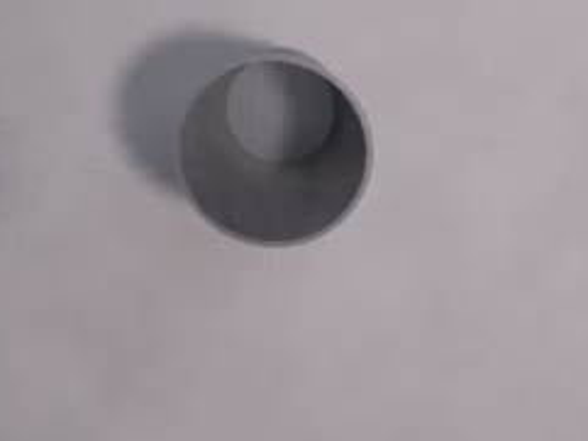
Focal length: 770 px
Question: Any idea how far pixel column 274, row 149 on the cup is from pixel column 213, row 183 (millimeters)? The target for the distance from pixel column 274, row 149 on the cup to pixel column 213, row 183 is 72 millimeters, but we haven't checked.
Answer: Estimated: 58 millimeters.

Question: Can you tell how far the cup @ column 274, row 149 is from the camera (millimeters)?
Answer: It's roughly 433 millimeters from the lens.

